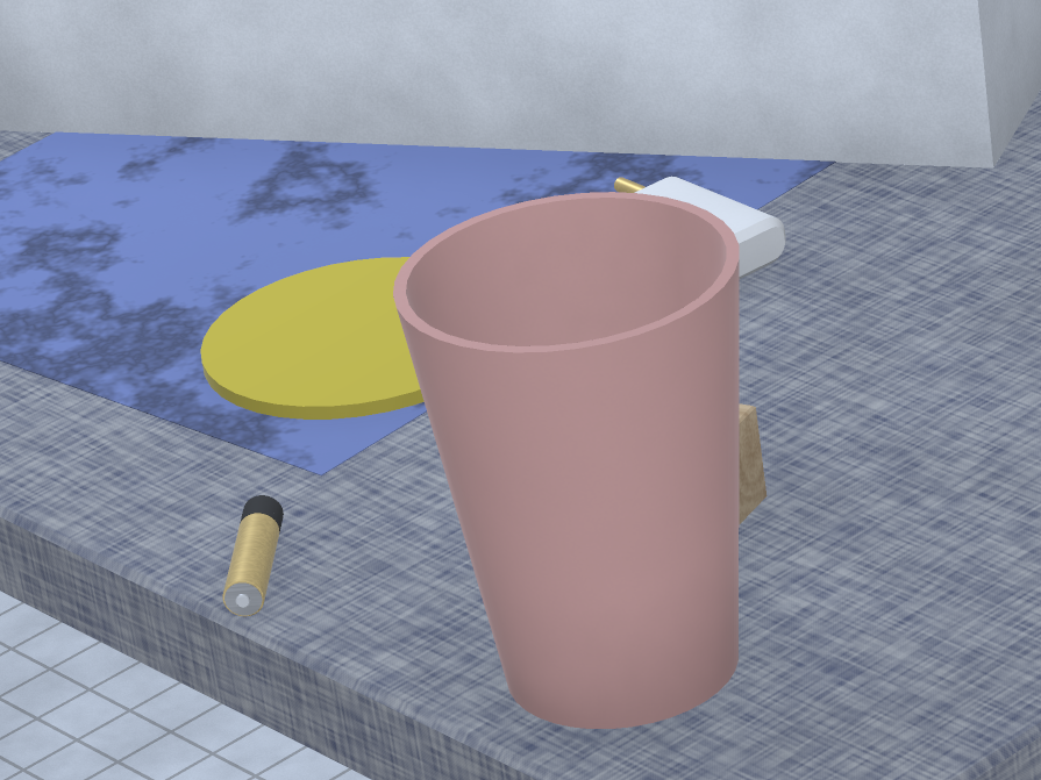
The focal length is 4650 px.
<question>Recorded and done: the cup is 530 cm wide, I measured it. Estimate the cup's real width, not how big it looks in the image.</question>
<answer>About 6.9 cm, going by the photo. Is 530 cm a typo?</answer>
